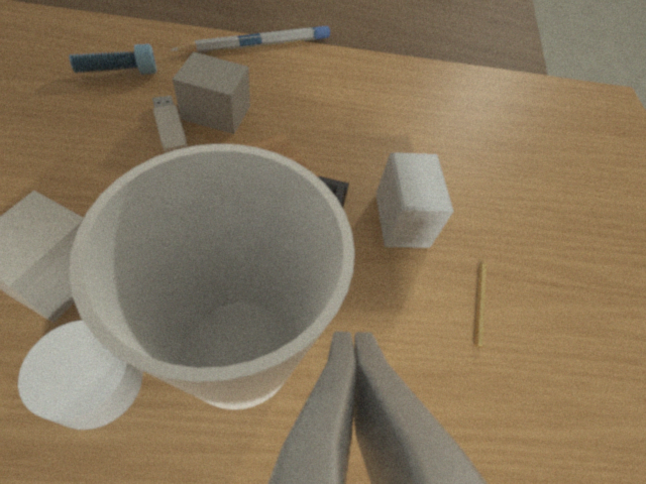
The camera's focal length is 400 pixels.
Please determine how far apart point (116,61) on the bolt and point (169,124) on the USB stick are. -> Estimated: 2.7 inches.
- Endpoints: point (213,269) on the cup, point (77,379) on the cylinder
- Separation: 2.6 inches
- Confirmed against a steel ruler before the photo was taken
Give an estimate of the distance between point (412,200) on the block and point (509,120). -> Straight line: 6.4 inches.
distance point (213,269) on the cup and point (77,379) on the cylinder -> 2.6 inches
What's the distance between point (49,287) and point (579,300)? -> 10.8 inches
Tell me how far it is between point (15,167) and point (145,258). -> 6.3 inches
